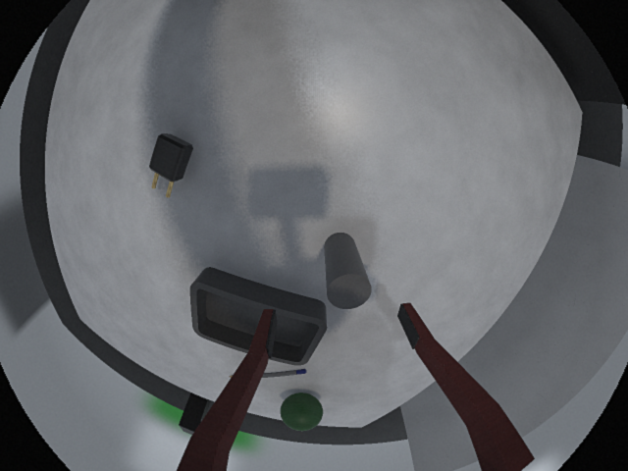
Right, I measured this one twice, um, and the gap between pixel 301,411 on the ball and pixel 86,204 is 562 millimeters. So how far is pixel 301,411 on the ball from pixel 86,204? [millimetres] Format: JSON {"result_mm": 562}
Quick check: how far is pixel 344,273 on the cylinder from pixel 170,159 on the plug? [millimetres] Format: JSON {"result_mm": 205}
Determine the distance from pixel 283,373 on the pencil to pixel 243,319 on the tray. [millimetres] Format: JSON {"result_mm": 153}
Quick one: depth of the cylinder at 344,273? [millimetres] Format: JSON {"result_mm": 156}
